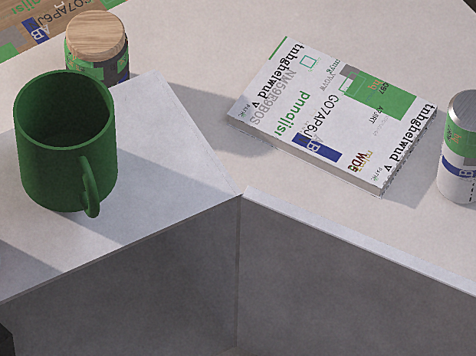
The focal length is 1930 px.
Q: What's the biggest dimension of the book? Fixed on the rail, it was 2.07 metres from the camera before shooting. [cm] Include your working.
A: Distance ≈ 207.0 cm, as given
Edge pixels: (254, 77), (410, 153)
Span in pixels = sqrt((410 - 254)^2 + (153 - 77)^2) = 174 px
Actual span = distance * span in pixels / focal length = 207.0 * 174 / 1930 = 18.7 cm
